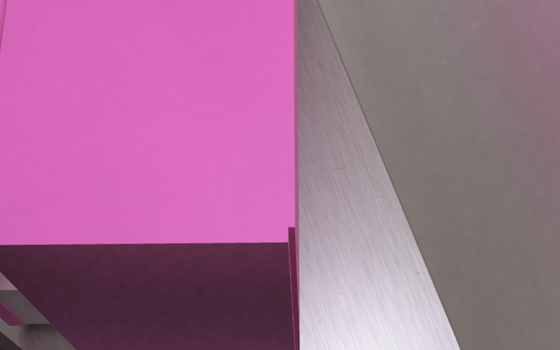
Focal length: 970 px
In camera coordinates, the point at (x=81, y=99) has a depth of 530 millimeters.
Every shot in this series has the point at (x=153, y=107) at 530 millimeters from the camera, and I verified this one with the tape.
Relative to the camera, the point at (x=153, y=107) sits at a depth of 530 millimeters.
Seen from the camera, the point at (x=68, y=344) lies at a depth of 768 millimeters.
